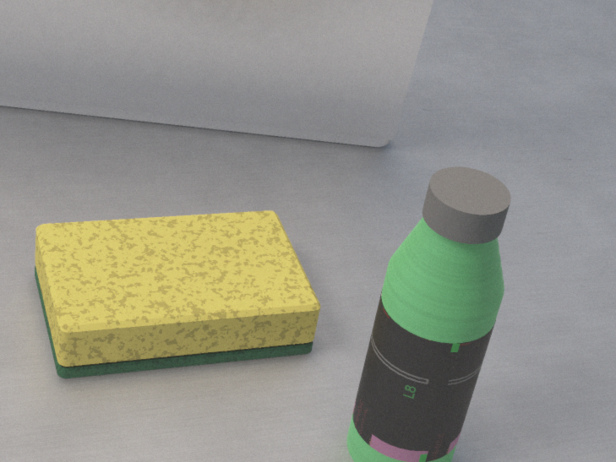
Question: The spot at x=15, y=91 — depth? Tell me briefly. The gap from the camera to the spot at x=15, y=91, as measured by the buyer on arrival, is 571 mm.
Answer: Based on your figure, 571 mm.

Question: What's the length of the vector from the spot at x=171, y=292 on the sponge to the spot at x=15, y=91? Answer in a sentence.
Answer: It comes to 166 mm.

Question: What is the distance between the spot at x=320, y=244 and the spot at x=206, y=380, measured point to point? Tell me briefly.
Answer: Straight line: 99 mm.

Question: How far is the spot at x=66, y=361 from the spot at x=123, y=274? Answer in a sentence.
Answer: It comes to 39 mm.

